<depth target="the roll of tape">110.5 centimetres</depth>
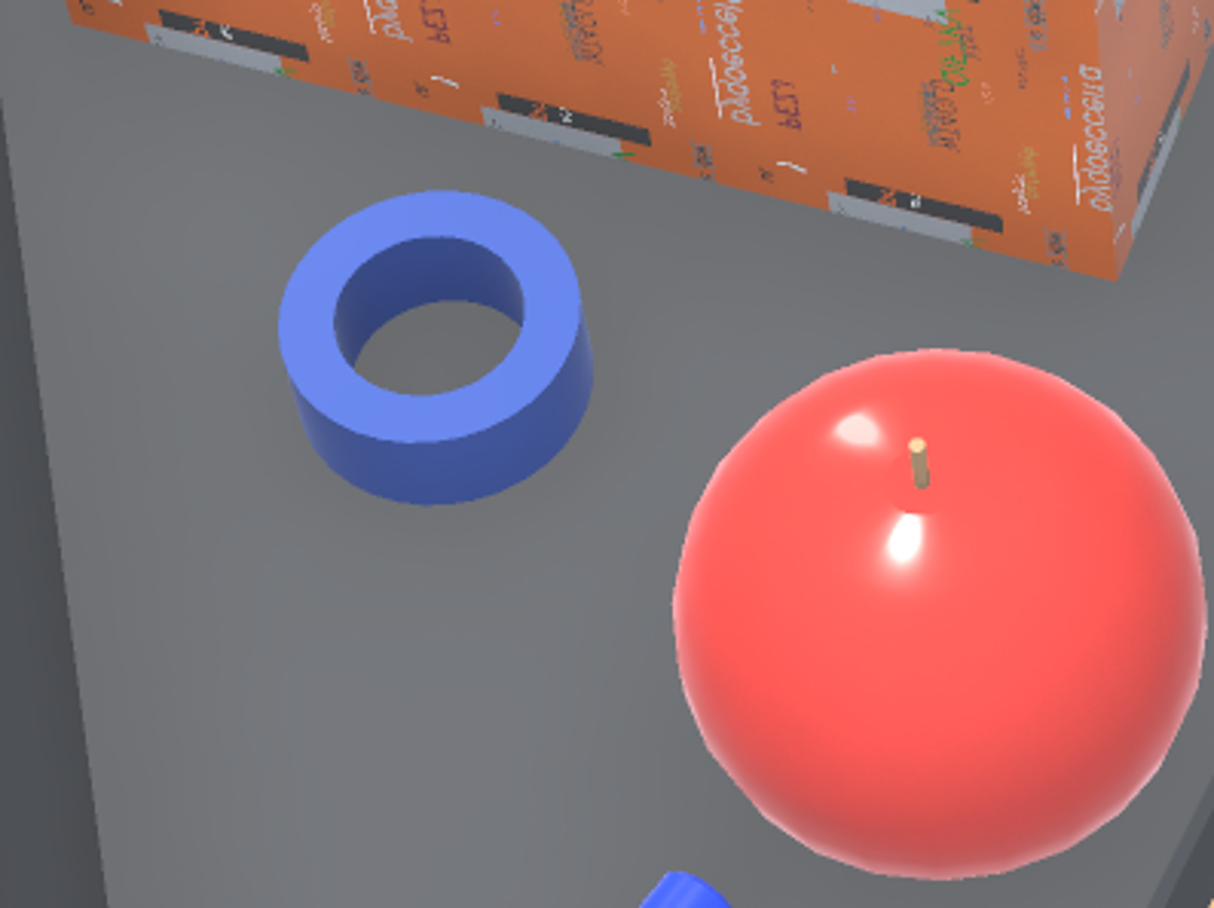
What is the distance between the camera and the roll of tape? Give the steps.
Depth = 110.5 cm (as stated)
There's nothing to calculate: the depth is 110.5 cm.
